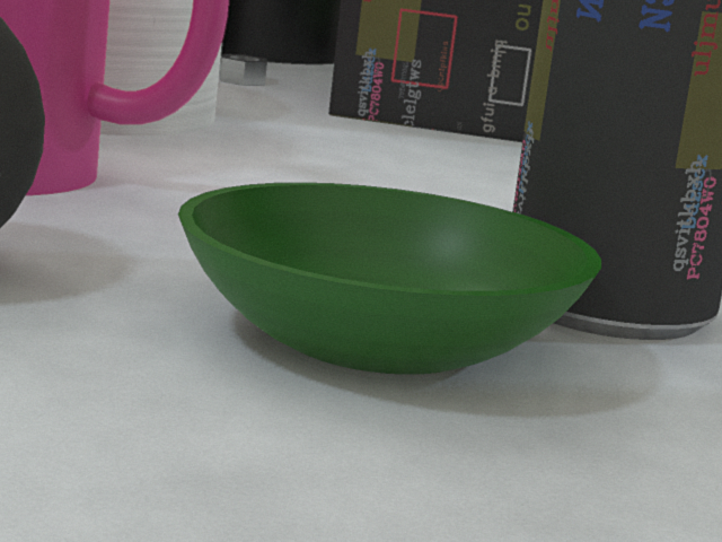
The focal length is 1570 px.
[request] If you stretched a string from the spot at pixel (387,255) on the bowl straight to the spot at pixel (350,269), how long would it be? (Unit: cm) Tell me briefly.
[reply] Roughly 1 cm.
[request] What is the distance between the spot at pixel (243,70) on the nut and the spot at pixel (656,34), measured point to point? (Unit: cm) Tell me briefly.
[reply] approx 34 cm
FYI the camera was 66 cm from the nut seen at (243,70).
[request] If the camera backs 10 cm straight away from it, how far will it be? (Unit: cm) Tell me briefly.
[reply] That comes to 76 cm.
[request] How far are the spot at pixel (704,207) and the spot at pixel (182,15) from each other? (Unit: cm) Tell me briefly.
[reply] 23 cm
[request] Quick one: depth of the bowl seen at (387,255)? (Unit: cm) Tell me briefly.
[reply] The camera is 37 cm from the bowl seen at (387,255).
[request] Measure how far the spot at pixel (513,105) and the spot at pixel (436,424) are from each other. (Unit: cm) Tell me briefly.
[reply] Straight line: 32 cm.
